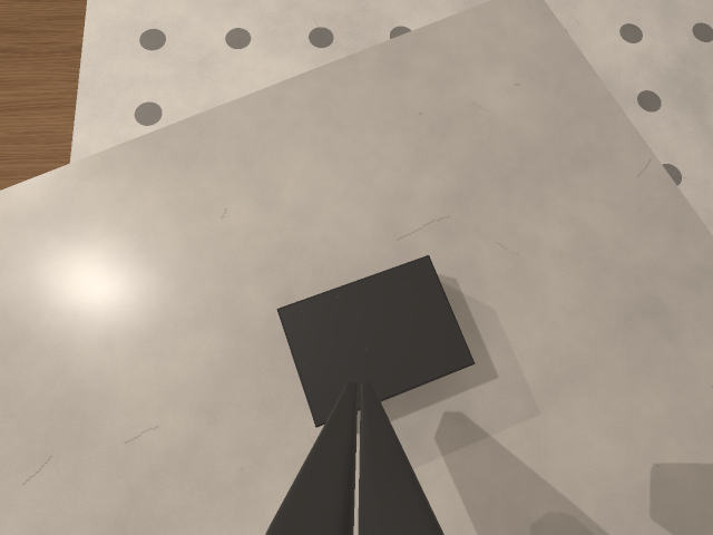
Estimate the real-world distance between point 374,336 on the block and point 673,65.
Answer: Around 0.286 meters
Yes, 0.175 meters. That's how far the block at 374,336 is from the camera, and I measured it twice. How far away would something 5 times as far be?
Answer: 0.875 meters
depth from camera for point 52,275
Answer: Around 0.202 meters
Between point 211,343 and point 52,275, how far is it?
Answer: Around 0.087 meters
